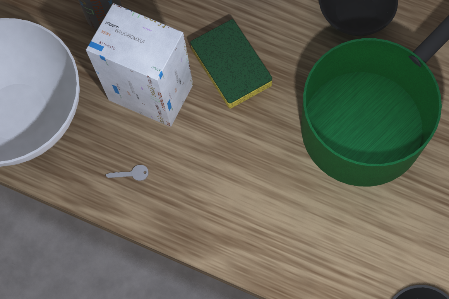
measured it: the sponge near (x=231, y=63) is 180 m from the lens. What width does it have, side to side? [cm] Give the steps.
180 m can't be right, so I'll go by the picture.
Depth ≈ 106.1 cm
Edges: (209, 77), (253, 49)
Span in pixels = √((253 - 209)² + (77 - 49)²) = 52 px
Focal length ≈ 790 px
Real span = depth × span in pixels / focal length = 106.1 × 52 / 790 = 7.0 cm
